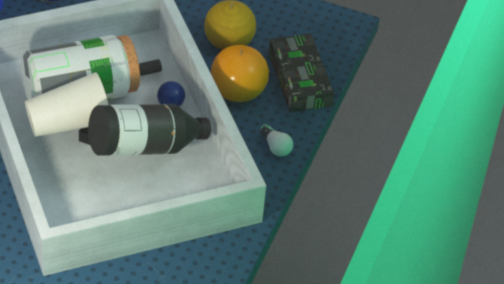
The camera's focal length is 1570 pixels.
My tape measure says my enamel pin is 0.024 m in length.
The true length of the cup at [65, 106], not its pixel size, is 0.11 m.
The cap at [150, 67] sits 2.26 m from the camera.
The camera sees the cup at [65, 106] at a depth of 2.1 m.
